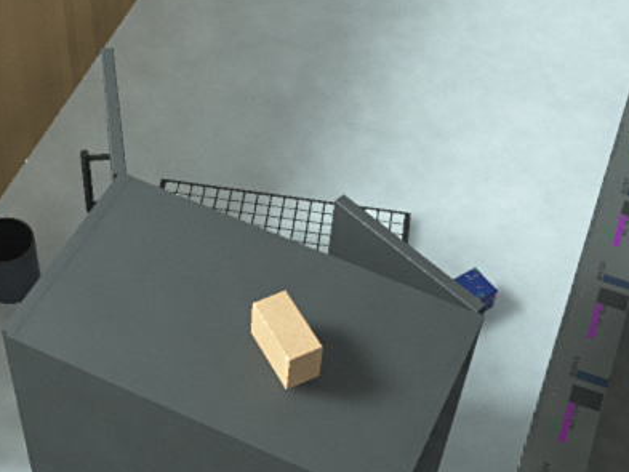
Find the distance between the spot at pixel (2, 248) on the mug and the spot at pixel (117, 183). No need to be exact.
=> 45 centimeters
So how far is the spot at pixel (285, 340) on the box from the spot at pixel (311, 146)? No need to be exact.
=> 78 centimeters
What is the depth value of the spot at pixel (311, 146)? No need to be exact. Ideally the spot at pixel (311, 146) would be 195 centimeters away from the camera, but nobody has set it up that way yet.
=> 189 centimeters
